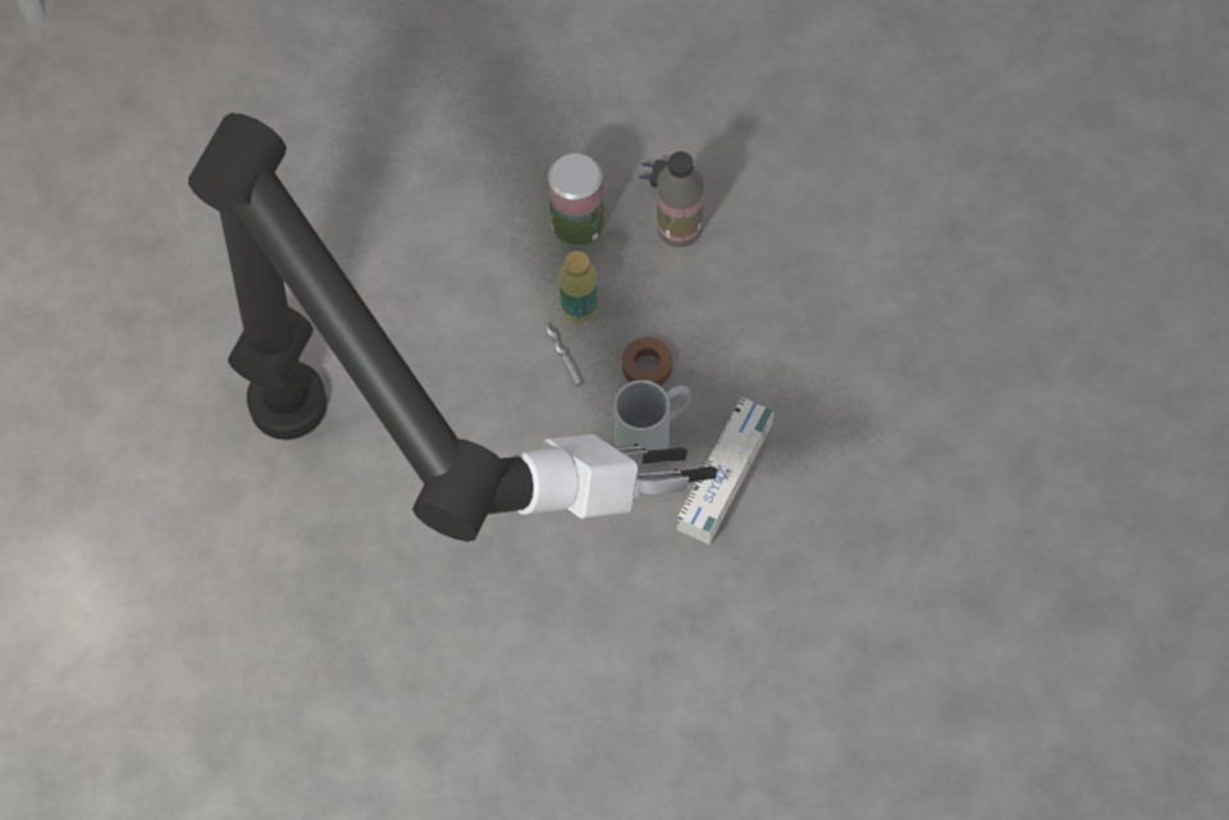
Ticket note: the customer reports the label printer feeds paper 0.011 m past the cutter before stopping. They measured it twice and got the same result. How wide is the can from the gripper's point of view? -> 0.06 m
